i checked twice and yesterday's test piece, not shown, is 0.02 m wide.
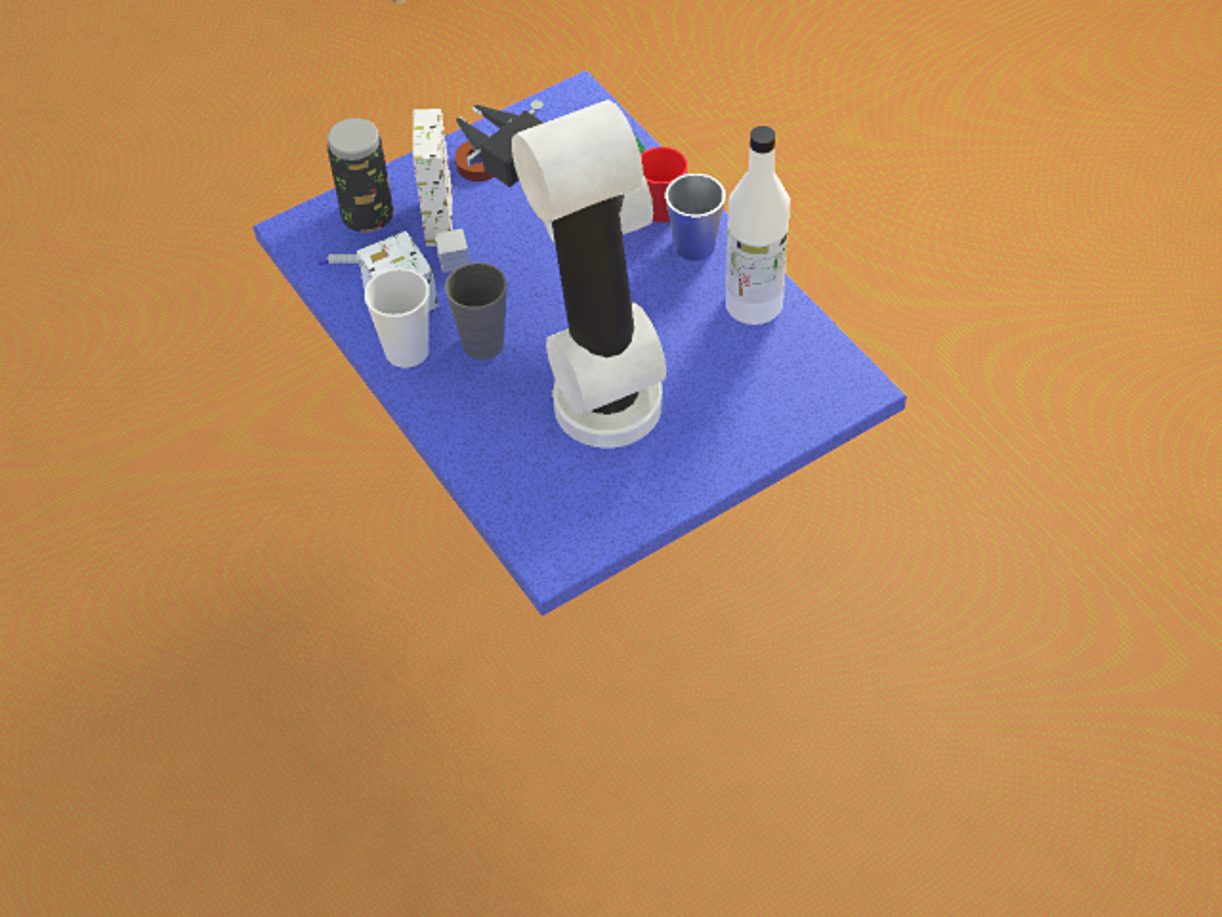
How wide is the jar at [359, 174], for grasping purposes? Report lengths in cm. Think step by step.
Depth ≈ 248.7 cm
Opposite edges: (335, 179), (385, 169)
Size in pixels = √((385 - 335)² + (179 - 169)²) = 51 px
Focal length ≈ 1880 px
Real size = depth × size in pixels / focal length = 248.7 × 51 / 1880 = 6.7 cm
